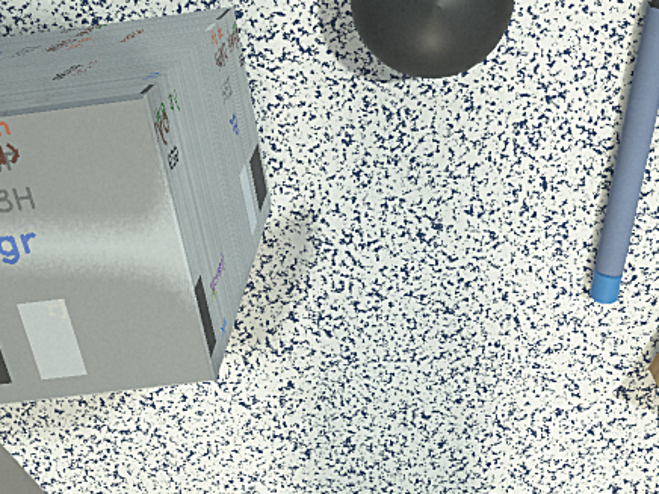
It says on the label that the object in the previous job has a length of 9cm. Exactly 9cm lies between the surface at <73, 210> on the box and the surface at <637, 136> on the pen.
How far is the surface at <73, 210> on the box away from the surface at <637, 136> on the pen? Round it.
9cm
